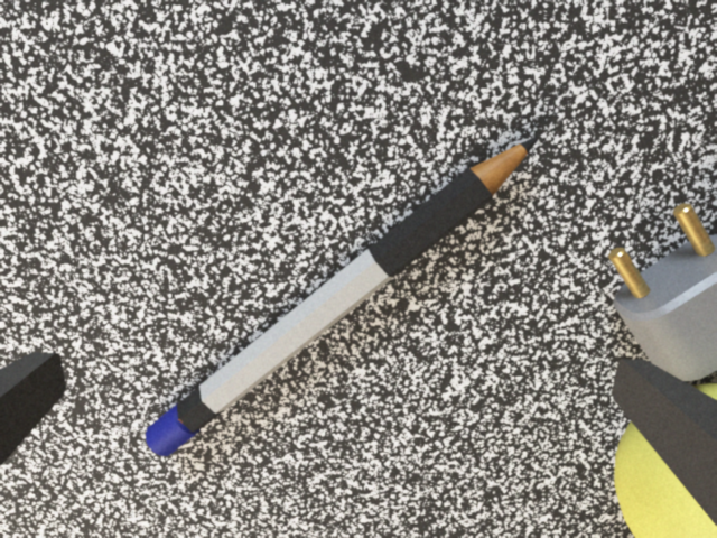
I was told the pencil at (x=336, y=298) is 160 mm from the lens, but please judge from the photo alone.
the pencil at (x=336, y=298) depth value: 135 mm
